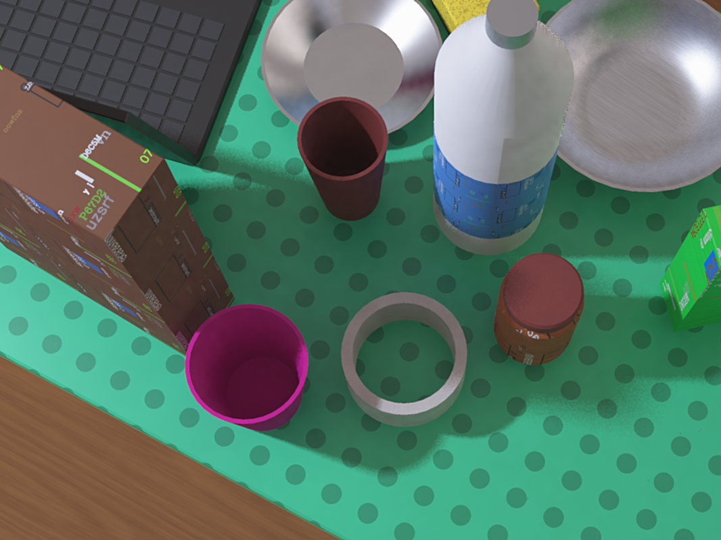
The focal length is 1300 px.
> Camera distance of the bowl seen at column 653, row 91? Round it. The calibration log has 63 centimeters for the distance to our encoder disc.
107 centimeters
